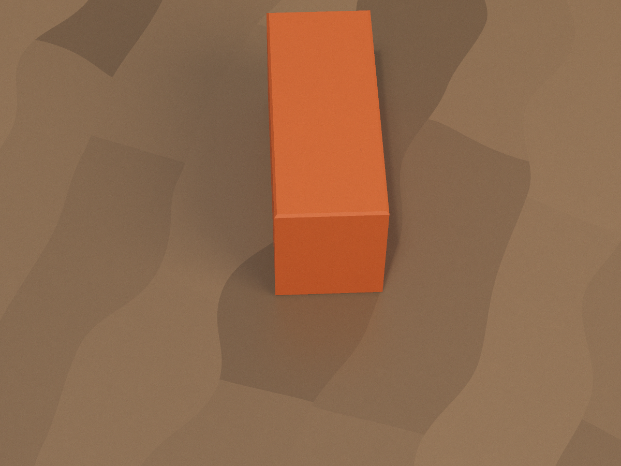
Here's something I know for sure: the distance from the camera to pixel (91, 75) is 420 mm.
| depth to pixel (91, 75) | 420 mm. |
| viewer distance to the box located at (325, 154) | 361 mm. |
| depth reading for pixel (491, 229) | 391 mm. |
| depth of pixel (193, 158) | 403 mm. |
